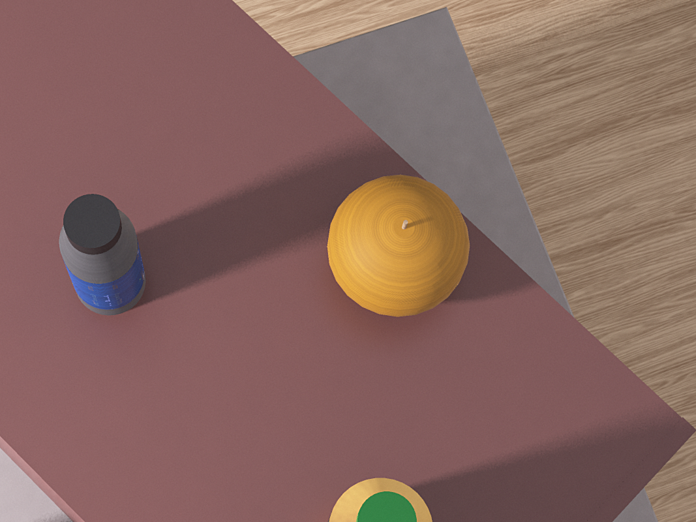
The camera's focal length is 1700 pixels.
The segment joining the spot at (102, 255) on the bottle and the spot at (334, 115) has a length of 20.8cm.
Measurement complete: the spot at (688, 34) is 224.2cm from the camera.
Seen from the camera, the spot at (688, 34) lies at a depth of 224.2cm.
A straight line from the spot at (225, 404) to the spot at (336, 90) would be 55.8cm long.
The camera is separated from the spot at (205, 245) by 102.7cm.
